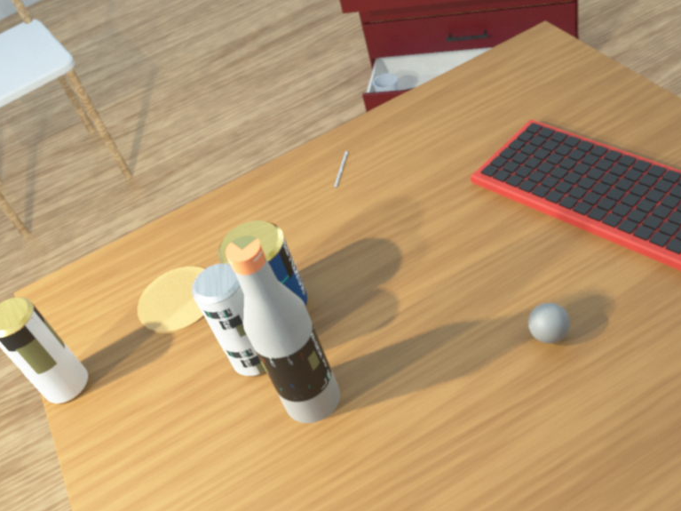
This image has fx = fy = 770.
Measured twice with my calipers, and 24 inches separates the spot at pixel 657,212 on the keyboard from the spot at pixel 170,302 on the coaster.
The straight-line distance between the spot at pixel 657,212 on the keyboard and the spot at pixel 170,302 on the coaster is 24 inches.
